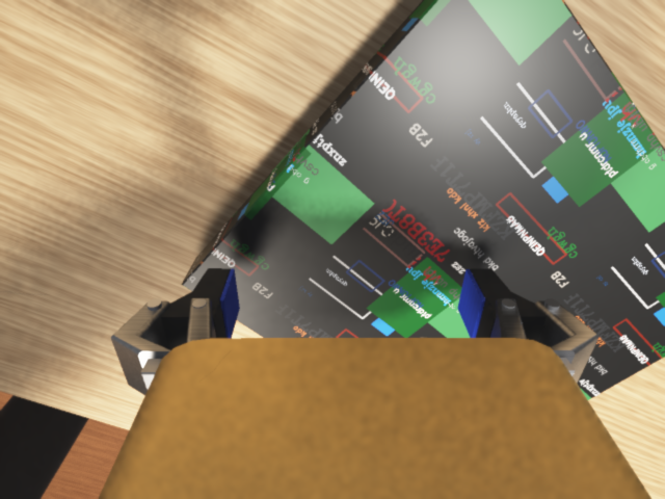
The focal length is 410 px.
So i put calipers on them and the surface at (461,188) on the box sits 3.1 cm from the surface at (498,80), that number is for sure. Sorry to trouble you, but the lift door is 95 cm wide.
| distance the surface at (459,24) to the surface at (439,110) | 2.1 cm. |
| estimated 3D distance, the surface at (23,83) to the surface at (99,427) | 115.1 cm. |
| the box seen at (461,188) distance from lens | 12.4 cm. |
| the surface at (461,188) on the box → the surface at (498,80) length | 3.1 cm. |
